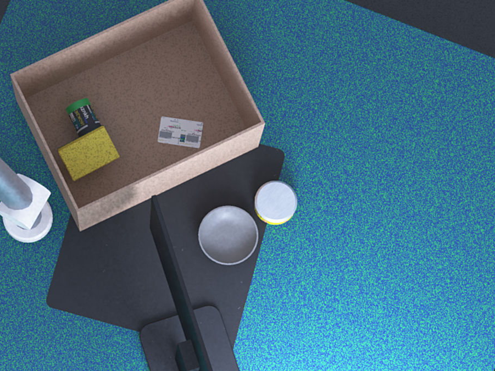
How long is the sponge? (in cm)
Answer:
10 centimeters
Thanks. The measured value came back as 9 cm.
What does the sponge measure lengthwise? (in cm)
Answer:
9 centimeters
